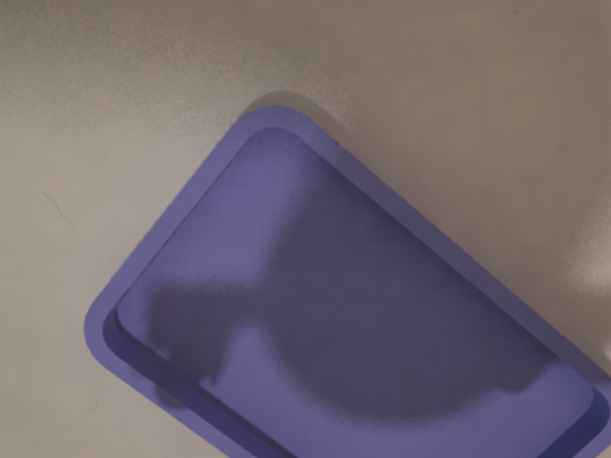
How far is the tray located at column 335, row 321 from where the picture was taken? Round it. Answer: around 0.16 m
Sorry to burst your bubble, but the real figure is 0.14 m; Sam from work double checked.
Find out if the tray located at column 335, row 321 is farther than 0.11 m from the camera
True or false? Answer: true
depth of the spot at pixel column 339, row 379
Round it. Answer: around 0.14 m
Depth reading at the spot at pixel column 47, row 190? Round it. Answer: around 0.14 m
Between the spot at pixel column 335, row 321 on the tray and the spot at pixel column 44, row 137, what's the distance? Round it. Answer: around 0.09 m
